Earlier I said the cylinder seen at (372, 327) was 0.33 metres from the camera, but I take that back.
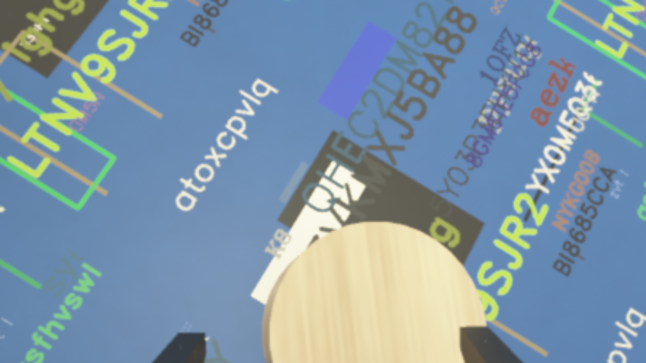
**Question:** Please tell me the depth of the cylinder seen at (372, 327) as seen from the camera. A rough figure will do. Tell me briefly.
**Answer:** The cylinder seen at (372, 327) is at a depth of 0.18 metres.

